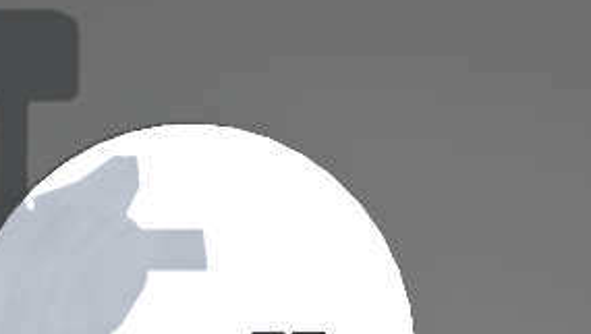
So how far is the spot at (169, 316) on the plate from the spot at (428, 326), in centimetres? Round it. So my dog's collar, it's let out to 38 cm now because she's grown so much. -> 15
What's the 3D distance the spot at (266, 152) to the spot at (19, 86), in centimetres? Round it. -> 16
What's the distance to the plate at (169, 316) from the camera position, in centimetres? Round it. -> 39
